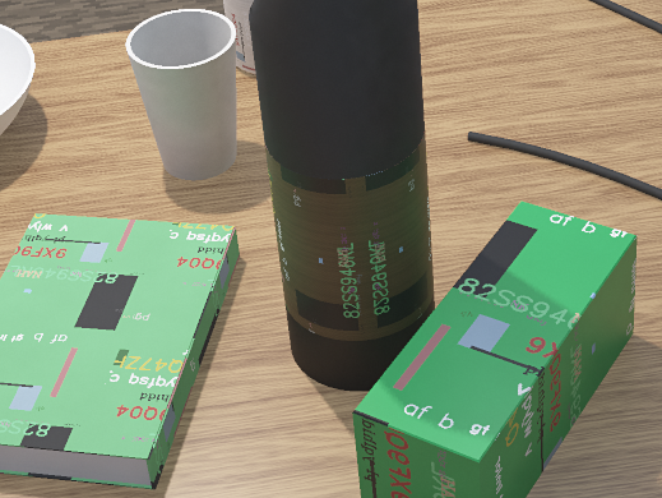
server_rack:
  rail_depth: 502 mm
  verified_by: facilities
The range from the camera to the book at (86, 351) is 952 mm.
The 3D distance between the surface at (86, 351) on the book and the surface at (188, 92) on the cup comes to 200 mm.
